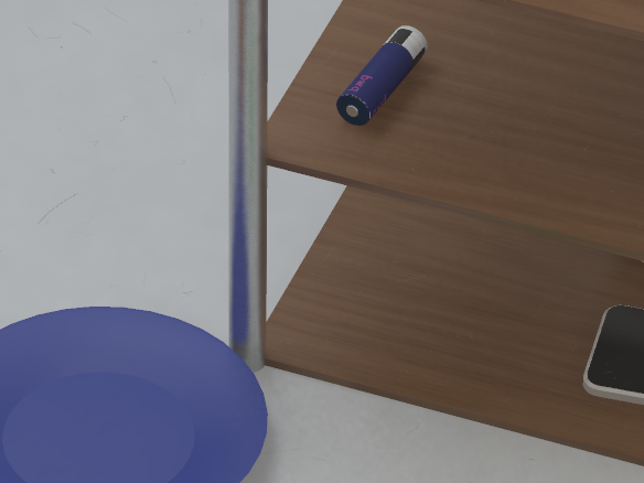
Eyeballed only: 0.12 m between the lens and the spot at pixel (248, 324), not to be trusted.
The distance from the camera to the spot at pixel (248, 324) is 2.72 m.
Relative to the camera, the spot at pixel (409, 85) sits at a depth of 2.7 m.
